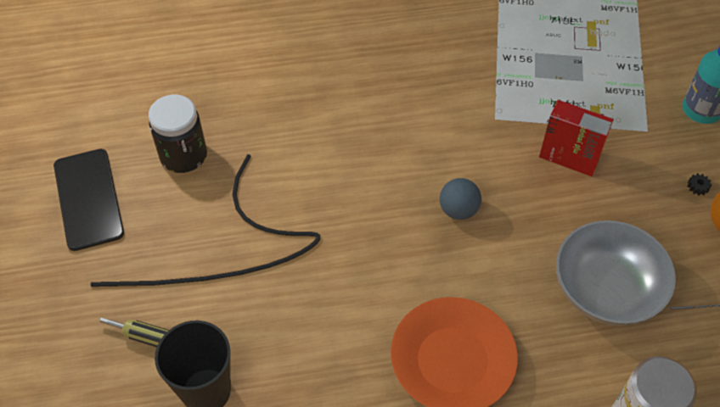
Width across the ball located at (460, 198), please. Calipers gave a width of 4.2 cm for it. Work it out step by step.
True size = 4.2 cm (as stated)
So the width is 4.2 cm.
